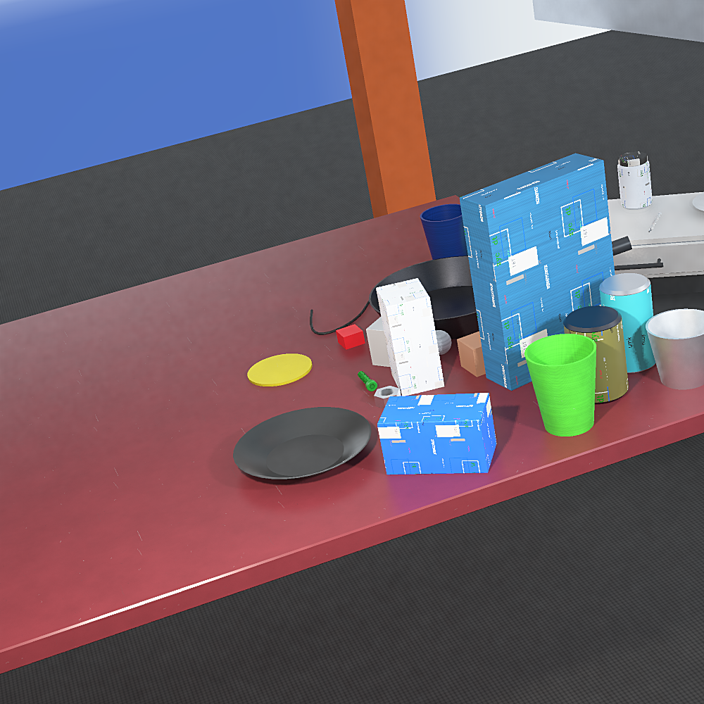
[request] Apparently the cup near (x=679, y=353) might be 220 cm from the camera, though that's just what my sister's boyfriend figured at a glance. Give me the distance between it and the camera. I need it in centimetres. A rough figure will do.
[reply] The range from the camera to the cup near (x=679, y=353) is 167 cm.
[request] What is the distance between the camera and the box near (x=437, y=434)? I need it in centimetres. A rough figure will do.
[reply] The box near (x=437, y=434) has a depth from the camera of 160 cm.
